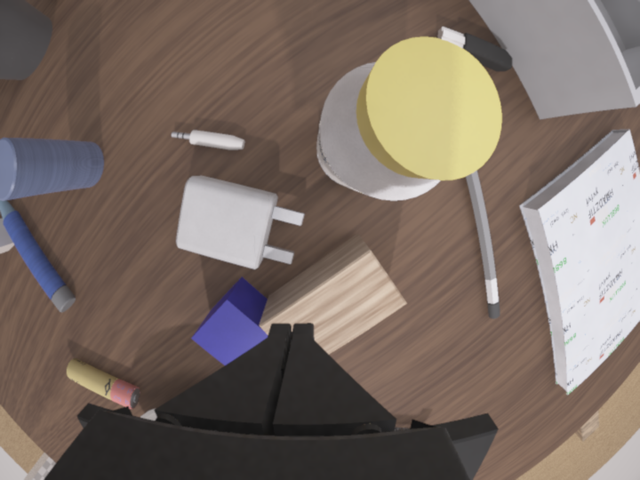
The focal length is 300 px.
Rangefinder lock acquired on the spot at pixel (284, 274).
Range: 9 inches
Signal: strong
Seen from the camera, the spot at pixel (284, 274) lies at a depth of 9 inches.
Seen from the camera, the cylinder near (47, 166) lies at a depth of 5 inches.
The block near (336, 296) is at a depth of 7 inches.
